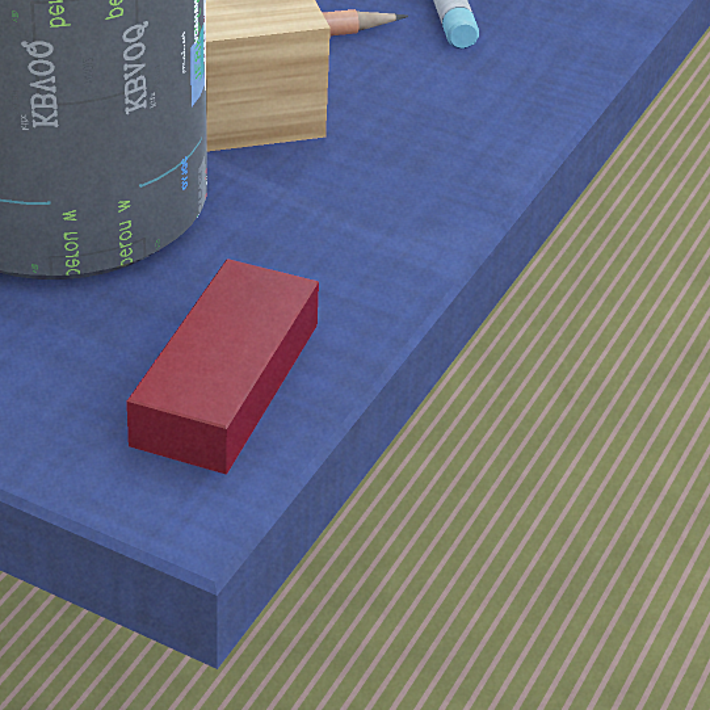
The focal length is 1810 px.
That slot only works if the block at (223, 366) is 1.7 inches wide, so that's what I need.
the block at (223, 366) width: 1.2 inches
